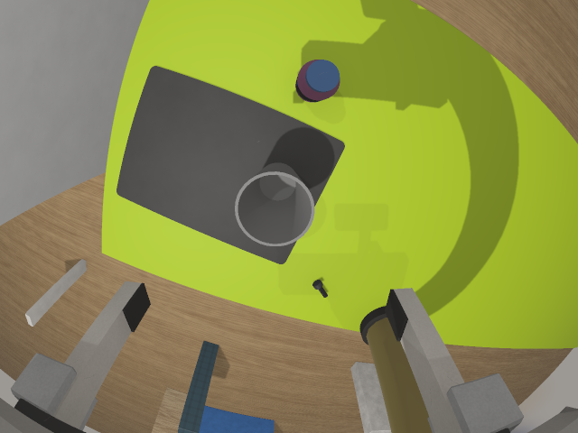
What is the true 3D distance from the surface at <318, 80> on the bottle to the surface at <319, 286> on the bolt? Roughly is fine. approximately 29 centimetres
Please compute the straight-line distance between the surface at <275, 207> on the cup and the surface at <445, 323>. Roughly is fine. approximately 43 centimetres
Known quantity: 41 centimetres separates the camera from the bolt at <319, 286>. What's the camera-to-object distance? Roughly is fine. 41 centimetres
